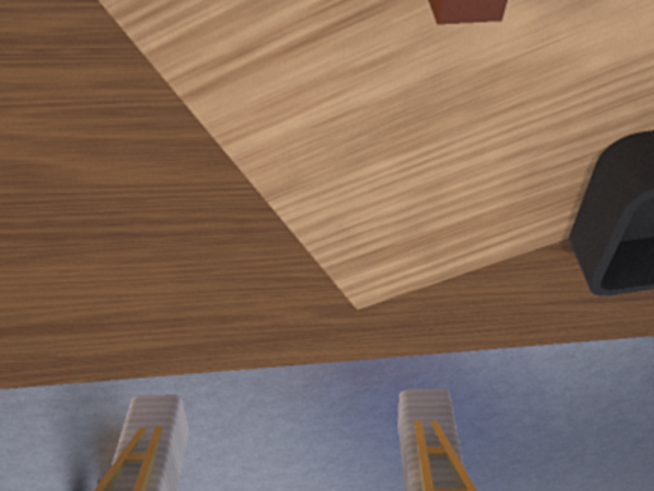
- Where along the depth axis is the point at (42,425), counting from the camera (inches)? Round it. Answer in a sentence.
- Measured from the camera, the point at (42,425) is 98 inches away.
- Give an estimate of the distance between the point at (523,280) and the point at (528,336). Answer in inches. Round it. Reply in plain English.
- Straight-line distance, the point at (523,280) to the point at (528,336): 4 inches.
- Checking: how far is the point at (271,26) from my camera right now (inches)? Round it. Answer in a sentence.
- The point at (271,26) sits 12 inches from the camera.
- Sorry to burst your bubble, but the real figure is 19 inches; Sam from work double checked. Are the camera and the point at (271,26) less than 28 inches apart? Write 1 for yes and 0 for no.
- 1
